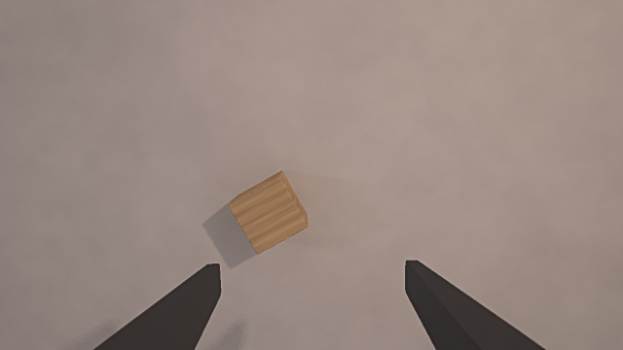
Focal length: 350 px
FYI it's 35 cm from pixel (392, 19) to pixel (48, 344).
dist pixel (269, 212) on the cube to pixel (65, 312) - 18.1 cm
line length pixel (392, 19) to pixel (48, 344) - 35 cm
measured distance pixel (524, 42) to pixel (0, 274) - 41.7 cm
